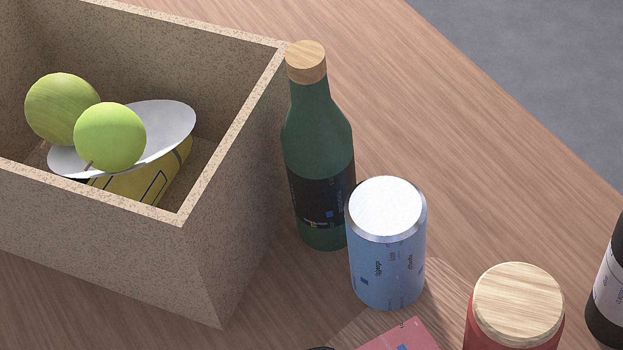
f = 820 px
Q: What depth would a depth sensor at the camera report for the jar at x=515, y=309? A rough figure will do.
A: 22 in.
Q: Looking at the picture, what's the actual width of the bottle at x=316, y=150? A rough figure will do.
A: 2 in.
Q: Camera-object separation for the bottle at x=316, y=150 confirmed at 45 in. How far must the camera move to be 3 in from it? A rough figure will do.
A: 42 in.
